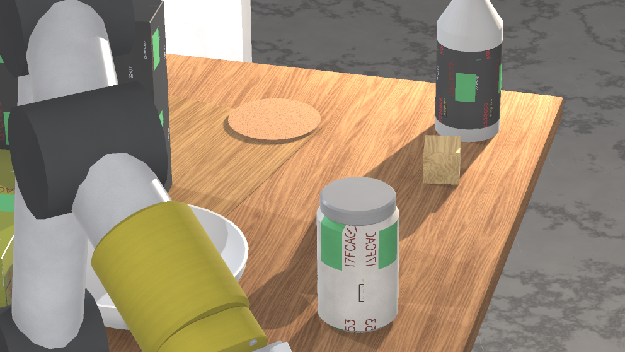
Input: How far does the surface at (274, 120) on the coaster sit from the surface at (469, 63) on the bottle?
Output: 0.23 m.
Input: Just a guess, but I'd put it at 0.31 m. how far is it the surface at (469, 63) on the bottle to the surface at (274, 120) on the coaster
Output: 0.23 m.
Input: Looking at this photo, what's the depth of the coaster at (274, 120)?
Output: 2.25 m.
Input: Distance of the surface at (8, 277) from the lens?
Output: 1.9 m.
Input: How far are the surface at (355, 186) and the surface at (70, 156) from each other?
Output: 0.59 m.
